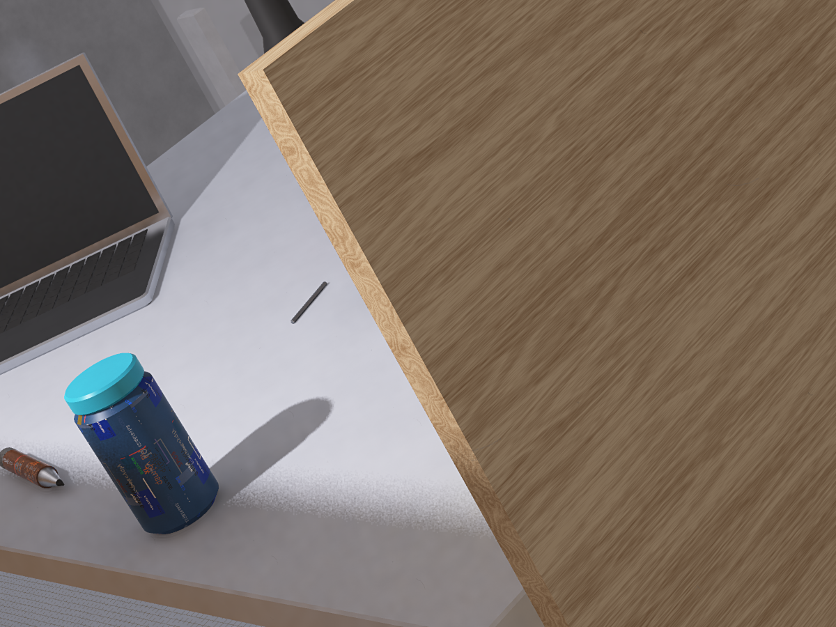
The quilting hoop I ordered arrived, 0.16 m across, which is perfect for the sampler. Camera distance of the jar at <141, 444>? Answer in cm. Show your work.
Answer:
True span ≈ 6.2 cm
Edge pixels: (105, 467), (180, 420)
Apparent span = √((180 - 105)² + (467 - 420)²) = 89 px
Focal length ≈ 1940 px
Depth = focal length · true span / apparent span = 1940 · 6.2 / 89 = 135.1 cm
